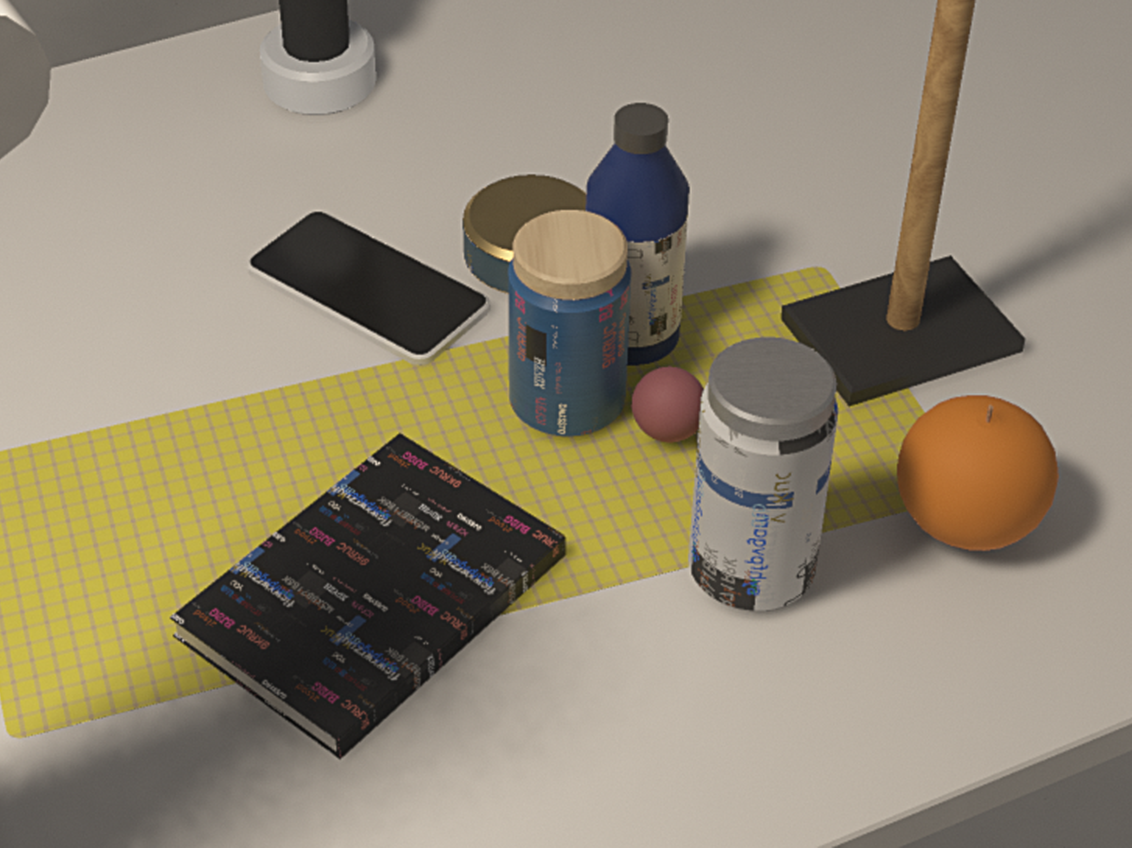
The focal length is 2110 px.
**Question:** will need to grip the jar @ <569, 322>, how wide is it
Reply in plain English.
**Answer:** 6.5 cm

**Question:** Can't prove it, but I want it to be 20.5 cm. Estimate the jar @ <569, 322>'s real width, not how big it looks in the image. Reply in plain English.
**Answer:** Something like 6.5 cm.

